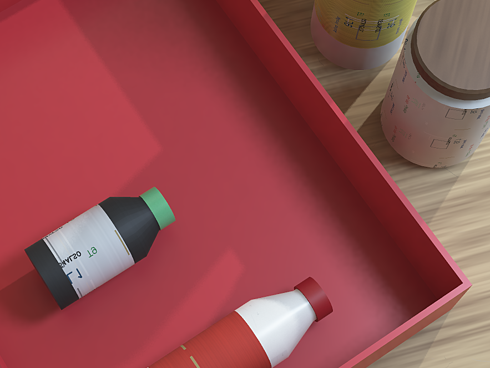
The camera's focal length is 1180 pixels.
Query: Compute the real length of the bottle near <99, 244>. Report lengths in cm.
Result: I make the bottle near <99, 244> about 10.6 centimeters.
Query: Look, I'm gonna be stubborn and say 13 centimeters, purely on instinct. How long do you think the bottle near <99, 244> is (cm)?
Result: close to 10.6 centimeters
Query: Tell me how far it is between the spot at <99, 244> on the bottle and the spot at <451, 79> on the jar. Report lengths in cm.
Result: About 27 centimeters.
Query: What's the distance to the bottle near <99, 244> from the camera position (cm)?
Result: 83.5 centimeters or so.
